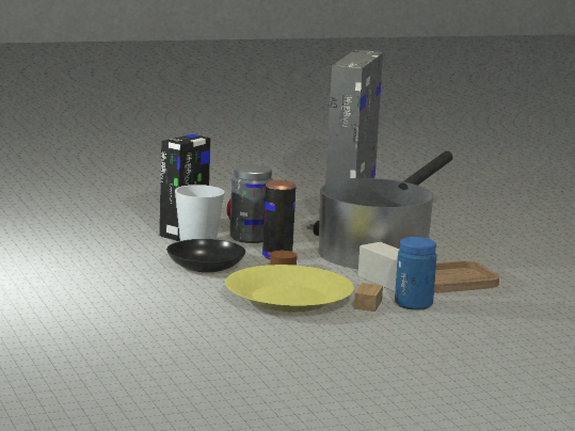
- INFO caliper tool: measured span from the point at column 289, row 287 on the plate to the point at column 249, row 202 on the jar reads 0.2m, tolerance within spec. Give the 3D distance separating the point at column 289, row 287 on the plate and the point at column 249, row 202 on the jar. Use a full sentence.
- Going straight from the point at column 289, row 287 on the plate to the point at column 249, row 202 on the jar covers 0.2m.
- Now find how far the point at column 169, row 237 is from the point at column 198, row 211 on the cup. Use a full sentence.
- As the crow flies, the point at column 198, row 211 on the cup to the point at column 169, row 237 is 0.1m.
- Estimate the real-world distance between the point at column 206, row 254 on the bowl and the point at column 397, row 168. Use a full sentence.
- Measured in 3D, the distance from the point at column 206, row 254 on the bowl to the point at column 397, row 168 is 0.6m.
